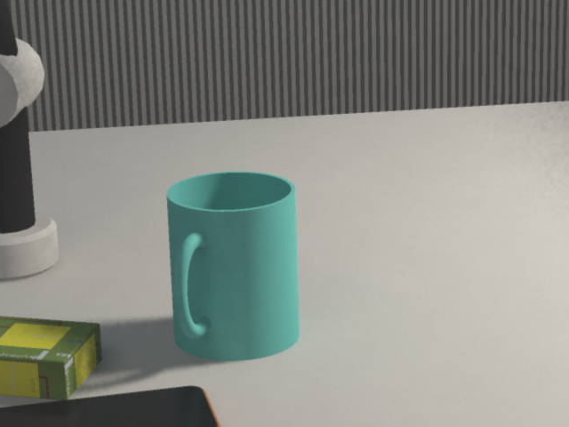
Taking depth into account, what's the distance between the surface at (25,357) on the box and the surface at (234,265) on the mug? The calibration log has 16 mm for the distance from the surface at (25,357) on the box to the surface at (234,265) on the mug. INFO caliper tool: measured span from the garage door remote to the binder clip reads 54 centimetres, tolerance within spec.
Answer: About 15.5 centimetres, going by the photo. Is 16 mm a typo?
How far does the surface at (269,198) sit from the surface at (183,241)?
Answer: approx. 10.7 centimetres
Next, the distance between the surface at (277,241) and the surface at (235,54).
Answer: approx. 223.6 centimetres
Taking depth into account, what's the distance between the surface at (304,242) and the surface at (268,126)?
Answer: approx. 35 centimetres
